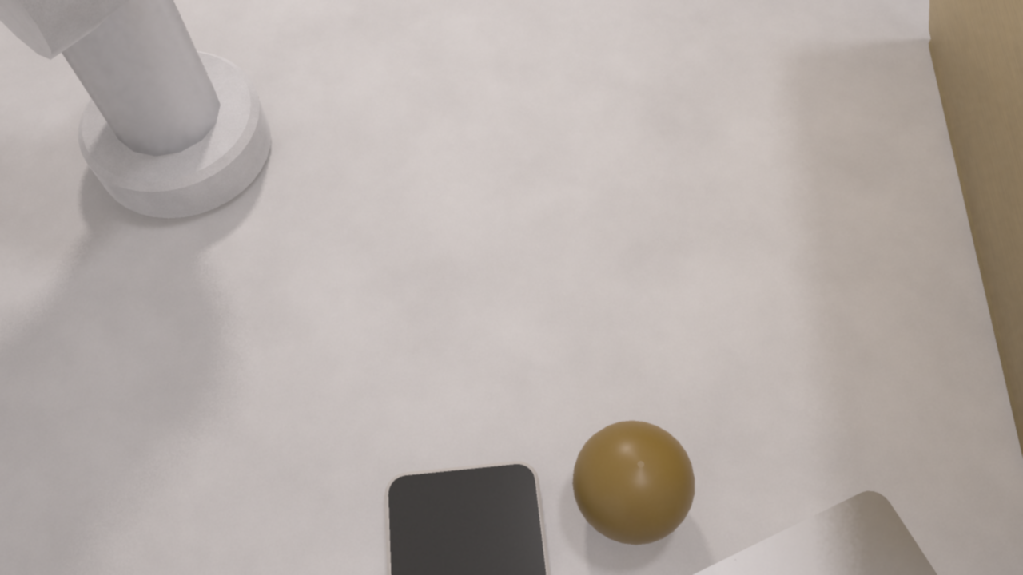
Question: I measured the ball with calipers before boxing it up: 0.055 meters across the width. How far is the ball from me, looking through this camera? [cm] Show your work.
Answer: Actual size = 5.5 cm (given)
Edges: (589, 438), (677, 526)
Apparent size = sqrt((677 - 589)^2 + (526 - 438)^2) = 124 px
Focal length ≈ 870 px
Depth = focal length * actual size / apparent size = 870 * 5.5 / 124 = 38.6 cm
